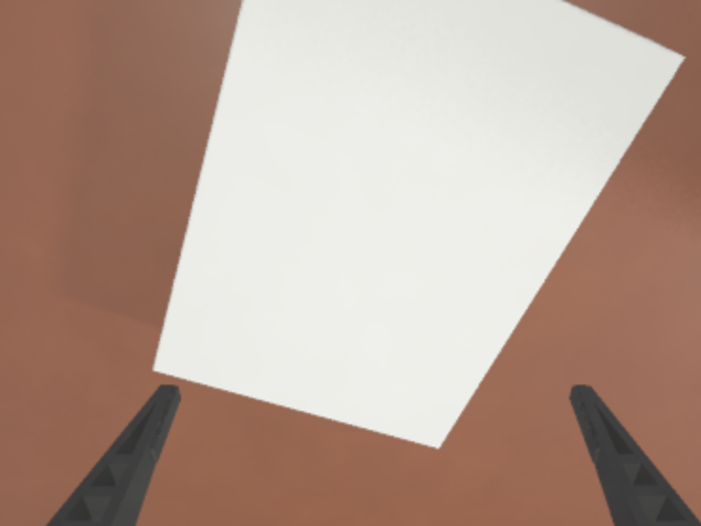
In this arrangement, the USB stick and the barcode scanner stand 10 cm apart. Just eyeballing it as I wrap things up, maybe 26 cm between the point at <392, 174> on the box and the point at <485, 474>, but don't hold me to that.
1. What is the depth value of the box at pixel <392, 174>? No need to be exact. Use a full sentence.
In camera coordinates, the box at pixel <392, 174> has a depth of 23 cm.
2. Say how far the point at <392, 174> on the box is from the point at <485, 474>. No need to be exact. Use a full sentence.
In the real scene, the point at <392, 174> on the box and the point at <485, 474> are separated by 21 cm, point to point.
